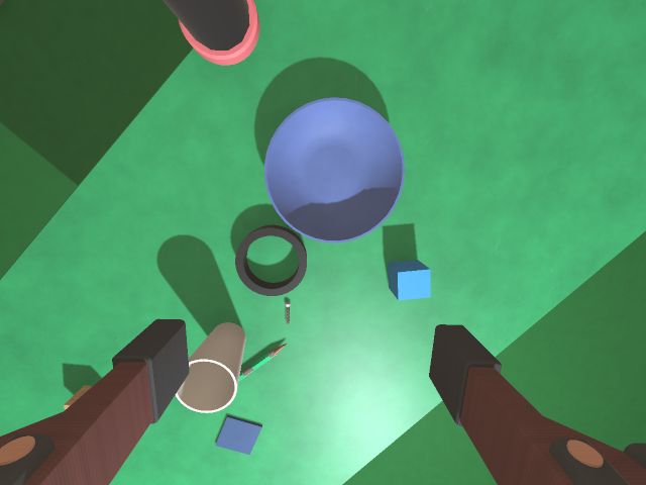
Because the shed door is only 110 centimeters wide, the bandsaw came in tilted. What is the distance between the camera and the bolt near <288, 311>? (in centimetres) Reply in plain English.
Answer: It's roughly 42 centimeters from the lens.
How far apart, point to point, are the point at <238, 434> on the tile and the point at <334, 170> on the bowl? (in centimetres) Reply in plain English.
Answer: About 46 centimeters.
